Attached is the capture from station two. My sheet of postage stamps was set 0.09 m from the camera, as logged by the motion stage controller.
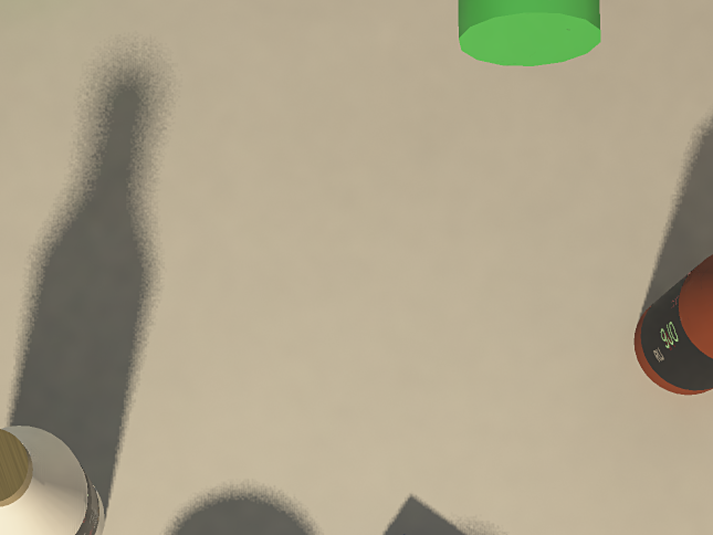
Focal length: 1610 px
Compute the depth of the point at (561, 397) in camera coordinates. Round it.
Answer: 0.9 m
